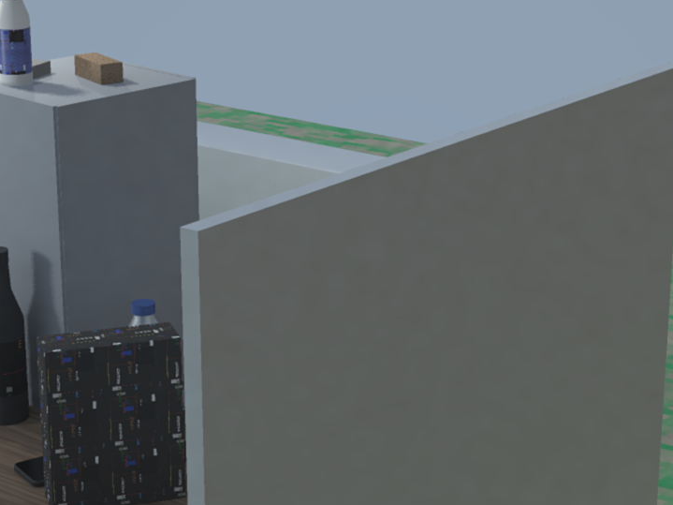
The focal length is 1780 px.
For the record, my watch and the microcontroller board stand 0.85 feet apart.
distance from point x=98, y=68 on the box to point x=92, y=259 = 0.8 feet
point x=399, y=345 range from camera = 5.7 feet
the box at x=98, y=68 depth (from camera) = 7.6 feet
